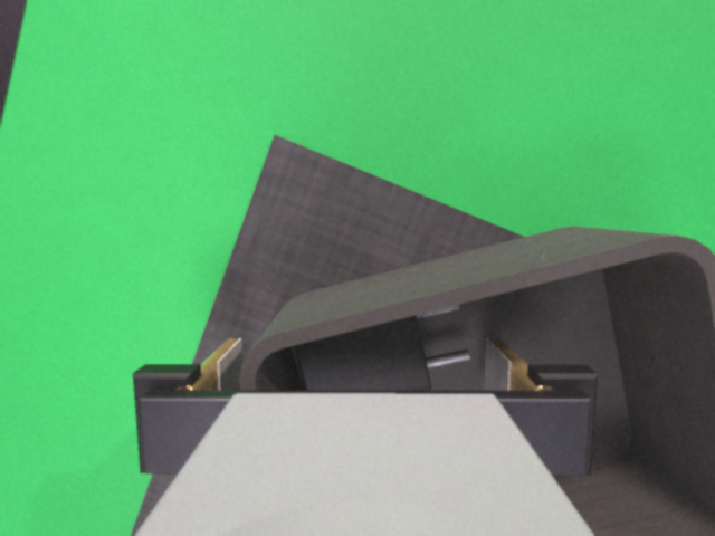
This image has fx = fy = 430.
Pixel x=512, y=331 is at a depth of 166mm.
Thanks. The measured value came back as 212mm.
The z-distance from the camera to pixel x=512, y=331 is 212mm.
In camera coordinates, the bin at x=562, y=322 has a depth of 211mm.
